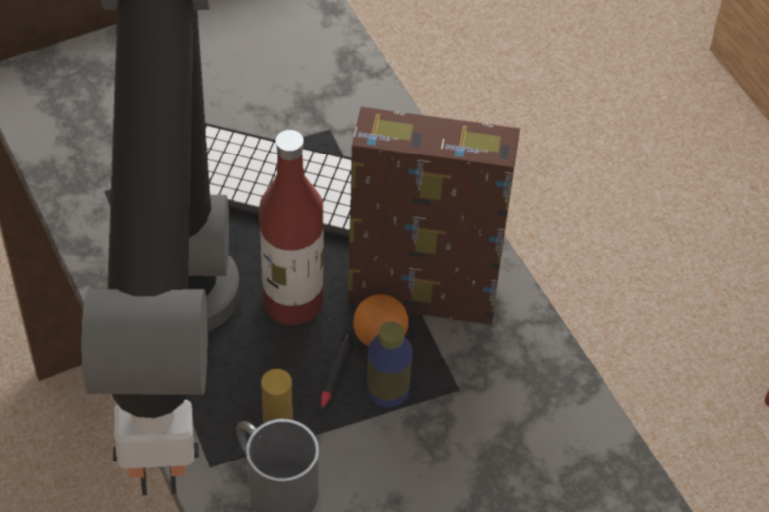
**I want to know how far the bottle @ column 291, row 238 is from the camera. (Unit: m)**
1.99 meters

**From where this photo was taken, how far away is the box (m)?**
1.97 meters

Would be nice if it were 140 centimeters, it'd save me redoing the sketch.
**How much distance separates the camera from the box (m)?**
1.97 meters

